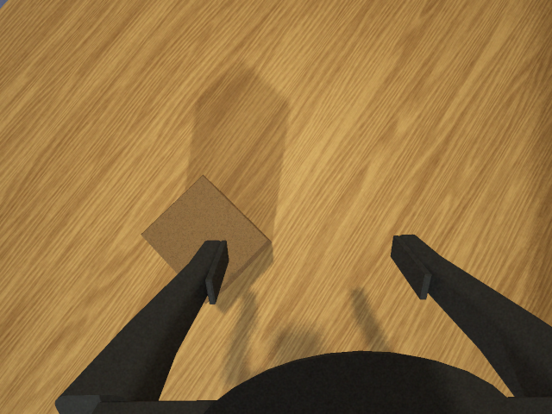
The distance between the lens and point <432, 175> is 0.247 m.
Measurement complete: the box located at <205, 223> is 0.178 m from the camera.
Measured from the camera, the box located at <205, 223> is 0.178 m away.
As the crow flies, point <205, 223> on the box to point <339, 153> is 0.144 m.
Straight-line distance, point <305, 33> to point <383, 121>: 0.121 m.
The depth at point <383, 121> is 0.257 m.
